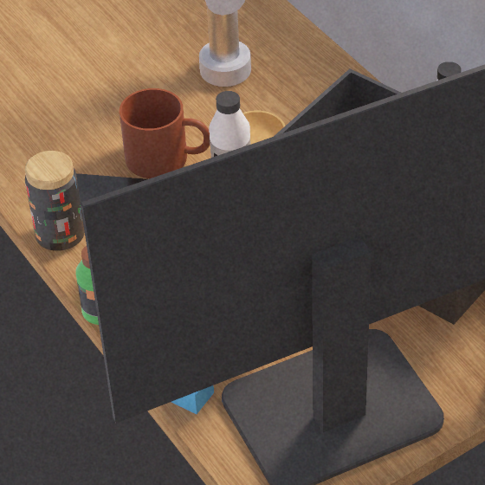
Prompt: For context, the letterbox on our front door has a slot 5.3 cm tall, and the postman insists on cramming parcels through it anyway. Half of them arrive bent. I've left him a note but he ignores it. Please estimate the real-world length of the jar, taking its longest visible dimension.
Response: 13 cm.

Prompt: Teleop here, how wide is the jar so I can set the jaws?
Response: 6 cm.

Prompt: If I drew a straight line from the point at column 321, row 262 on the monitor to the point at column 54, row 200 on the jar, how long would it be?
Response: 47 cm.

